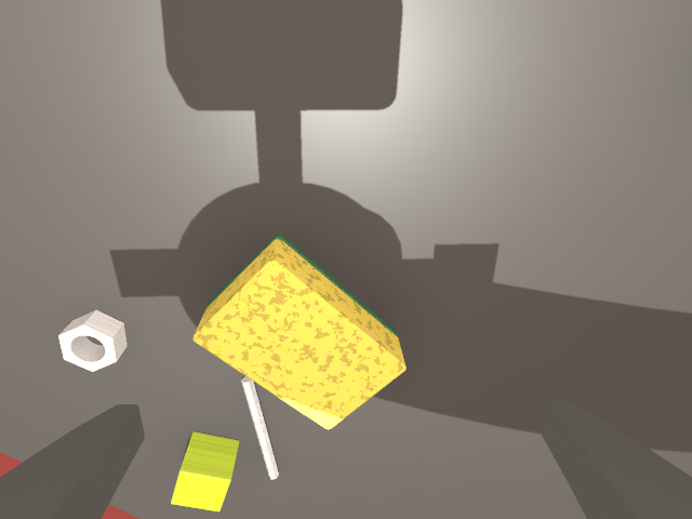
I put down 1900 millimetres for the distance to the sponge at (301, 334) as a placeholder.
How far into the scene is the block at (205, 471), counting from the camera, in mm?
241 millimetres
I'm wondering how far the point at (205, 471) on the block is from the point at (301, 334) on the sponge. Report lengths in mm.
114 millimetres
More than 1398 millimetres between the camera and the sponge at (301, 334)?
No
